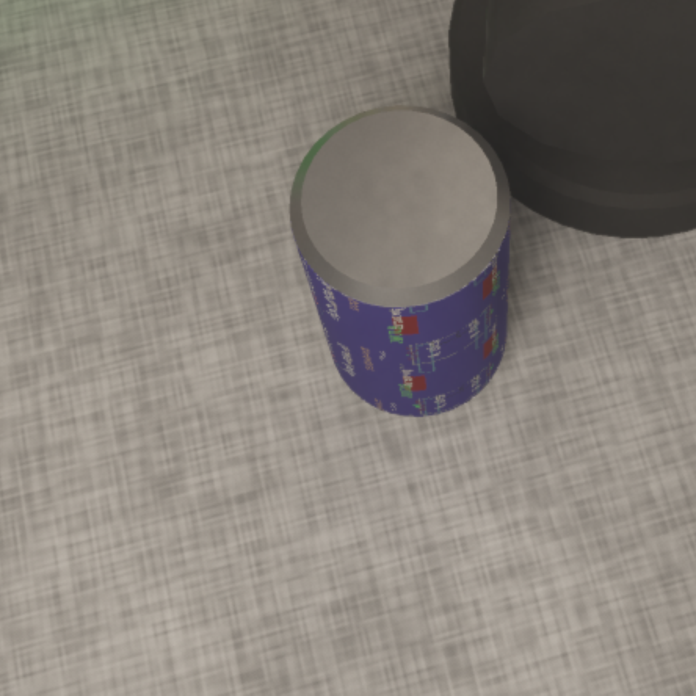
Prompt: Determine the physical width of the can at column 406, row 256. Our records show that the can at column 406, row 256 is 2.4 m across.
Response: 2.4 m can't be right. It looks like about 2.4in.

